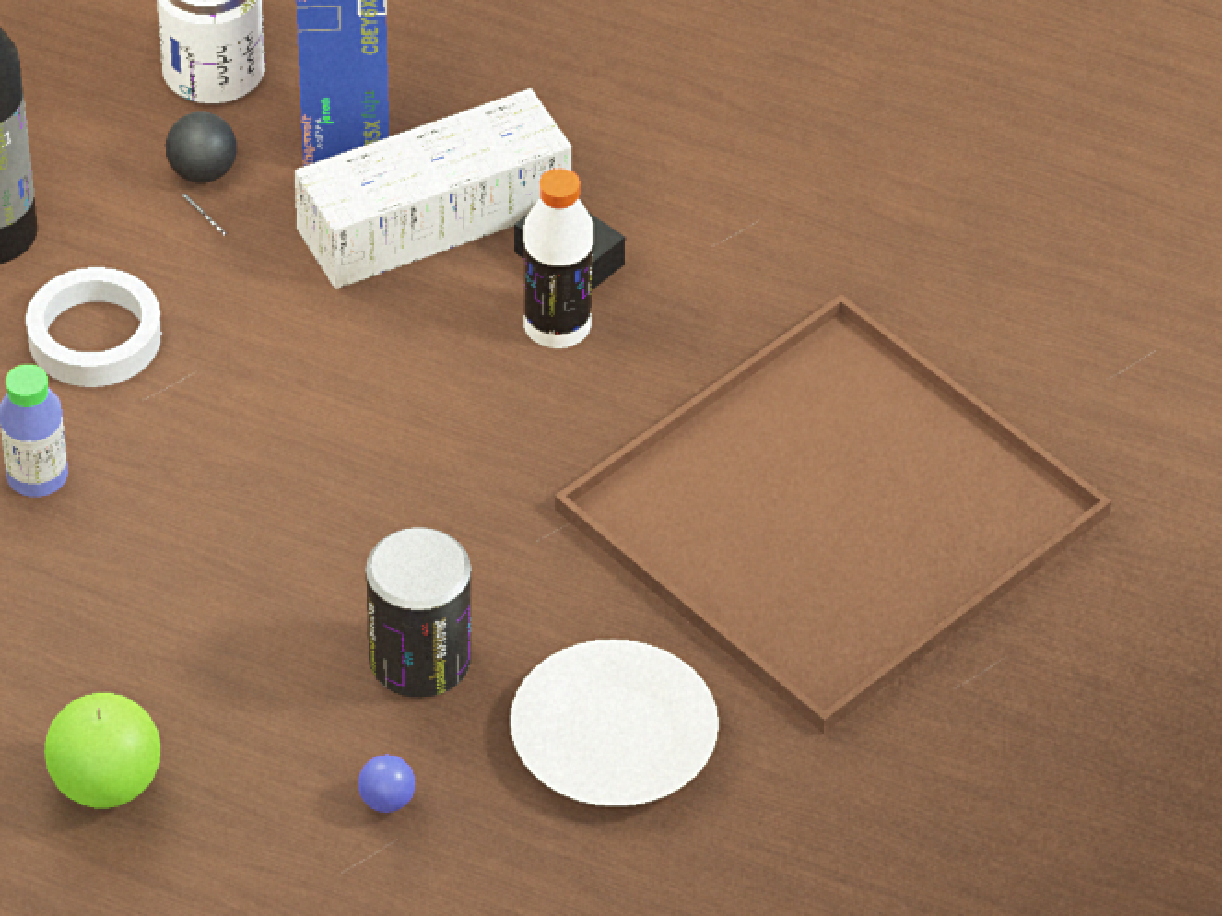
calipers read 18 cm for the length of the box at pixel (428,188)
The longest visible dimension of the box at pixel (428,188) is 18 cm.
